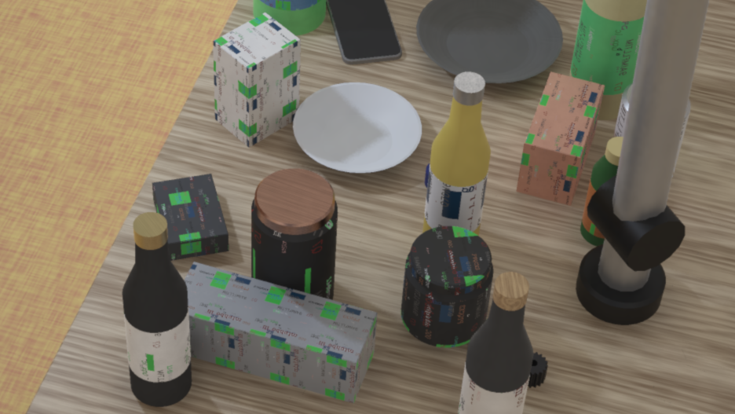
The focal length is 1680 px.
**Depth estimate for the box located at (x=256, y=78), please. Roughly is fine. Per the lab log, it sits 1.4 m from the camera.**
1.4 m.

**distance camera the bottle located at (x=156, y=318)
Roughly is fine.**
Around 1.2 m.

